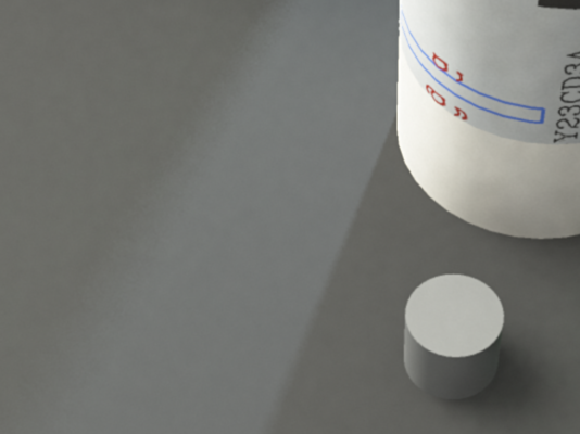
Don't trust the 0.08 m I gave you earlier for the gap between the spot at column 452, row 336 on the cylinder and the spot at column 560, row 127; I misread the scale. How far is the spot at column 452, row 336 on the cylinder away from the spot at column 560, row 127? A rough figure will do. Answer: 0.06 m
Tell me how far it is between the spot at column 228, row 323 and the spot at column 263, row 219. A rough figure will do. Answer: 0.03 m
